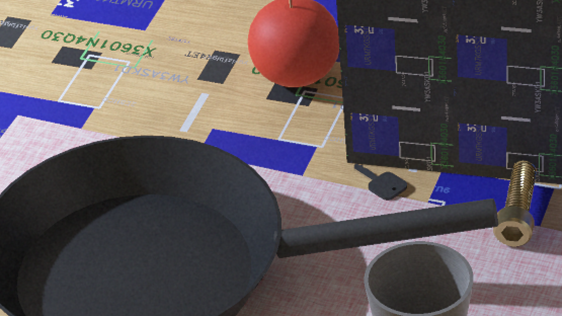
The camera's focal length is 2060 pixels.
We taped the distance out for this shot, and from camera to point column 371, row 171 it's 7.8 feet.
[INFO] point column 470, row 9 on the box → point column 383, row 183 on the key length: 0.8 feet.
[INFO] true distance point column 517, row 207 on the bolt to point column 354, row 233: 0.6 feet.
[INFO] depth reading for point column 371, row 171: 7.8 feet.
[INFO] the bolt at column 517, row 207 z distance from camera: 7.4 feet.
